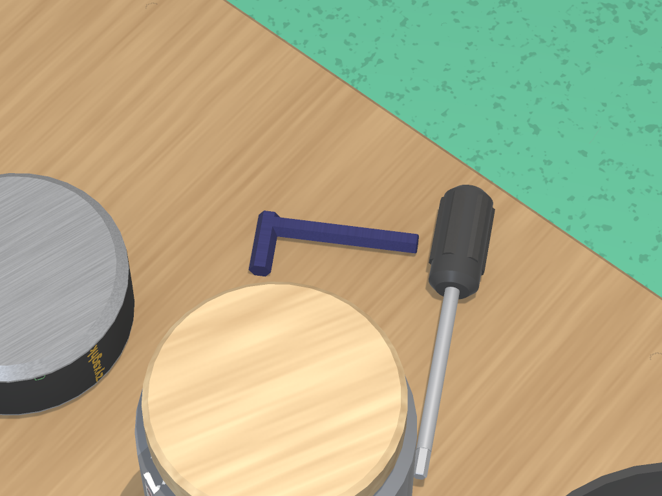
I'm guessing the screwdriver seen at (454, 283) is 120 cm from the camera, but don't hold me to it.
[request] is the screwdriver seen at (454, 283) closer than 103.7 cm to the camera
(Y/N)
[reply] Y
